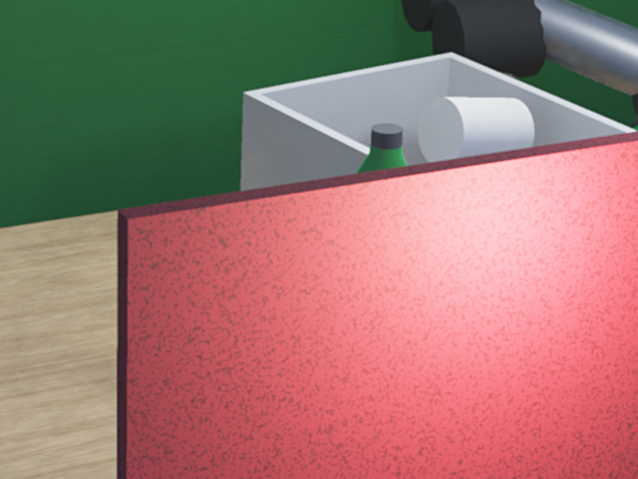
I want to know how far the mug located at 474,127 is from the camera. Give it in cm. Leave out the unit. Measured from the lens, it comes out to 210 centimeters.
210

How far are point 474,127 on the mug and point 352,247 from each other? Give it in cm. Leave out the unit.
64

